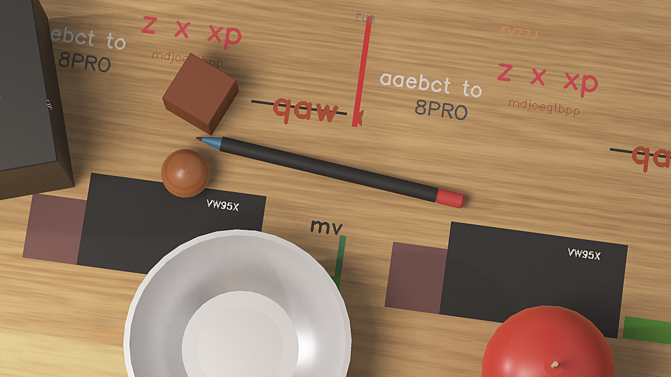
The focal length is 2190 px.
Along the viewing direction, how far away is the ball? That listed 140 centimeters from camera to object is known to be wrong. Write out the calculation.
True size ≈ 2.6 cm
Opposite edges: (161, 173), (209, 173)
Size in pixels = 209 − 161 = 48 px
Depth = focal length × true size ÷ size in pixels = 2190 × 2.6 ÷ 48 = 118.6 cm
